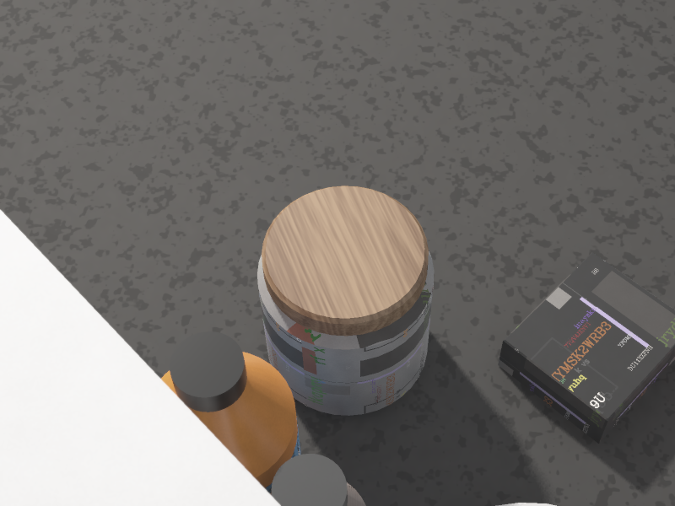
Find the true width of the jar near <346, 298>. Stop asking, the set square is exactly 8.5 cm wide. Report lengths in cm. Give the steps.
Distance from the camera ≈ 55.7 cm
Endpoints: (260, 301), (431, 301)
Span in the image = 431 - 260 = 171 px
Focal length ≈ 1120 px
True span = distance from the camera × span in the image / focal length = 55.7 × 171 / 1120 = 8.5 cm
